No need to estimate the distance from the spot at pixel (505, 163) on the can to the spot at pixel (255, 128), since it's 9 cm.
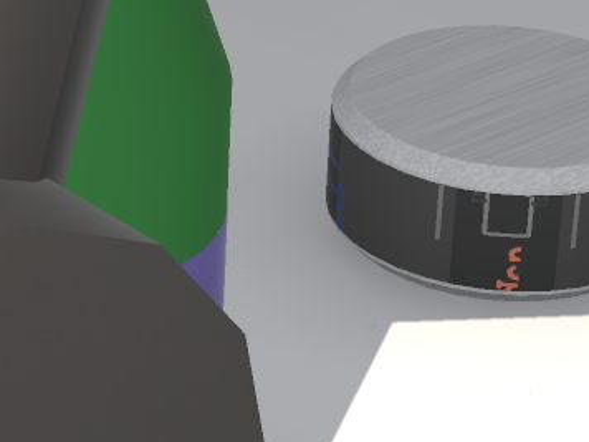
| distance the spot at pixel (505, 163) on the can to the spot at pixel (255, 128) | 9 cm. |
